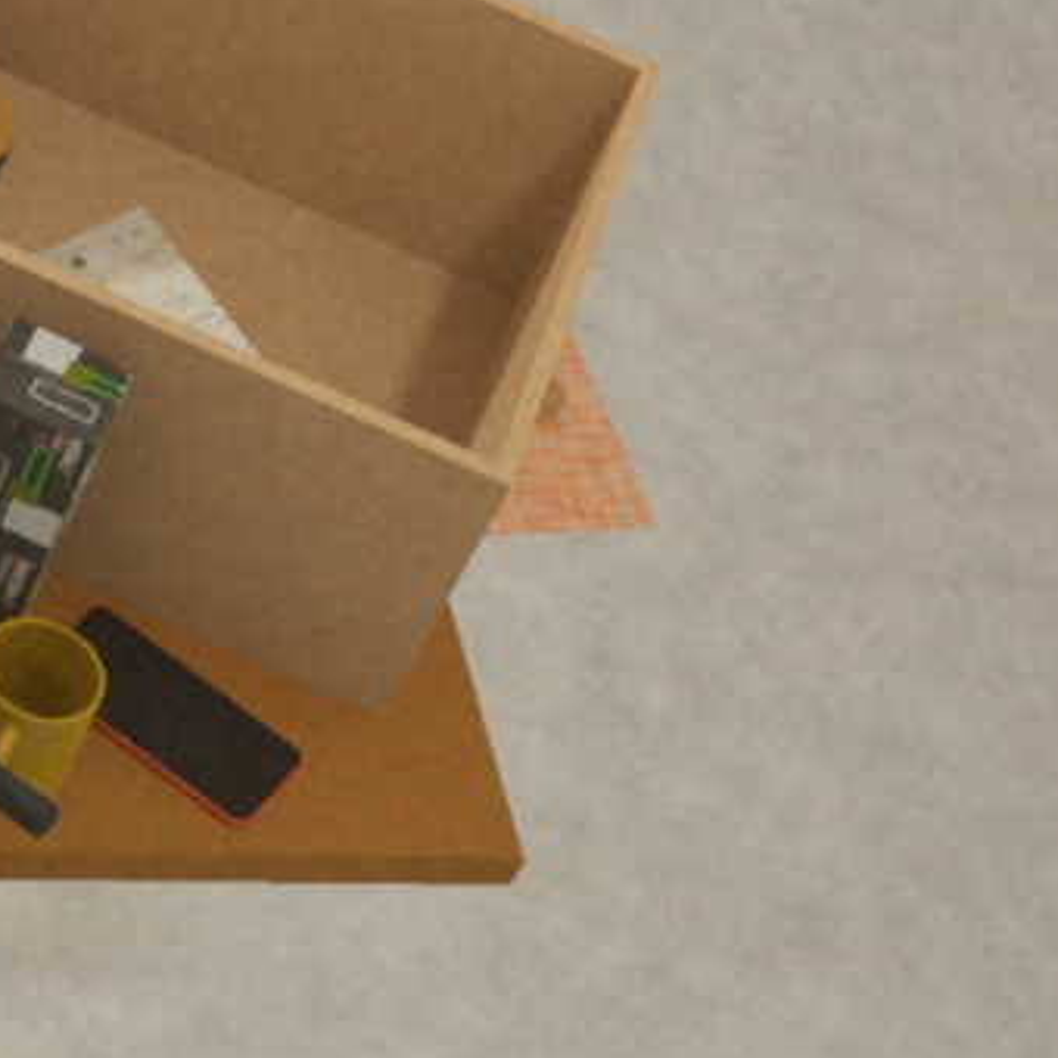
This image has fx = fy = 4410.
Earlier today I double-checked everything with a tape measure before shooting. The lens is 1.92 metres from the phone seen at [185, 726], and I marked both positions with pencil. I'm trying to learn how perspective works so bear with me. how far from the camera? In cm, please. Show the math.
Distance from the camera: about 192.0 cm (as stated)
So the depth is 192.0 cm.
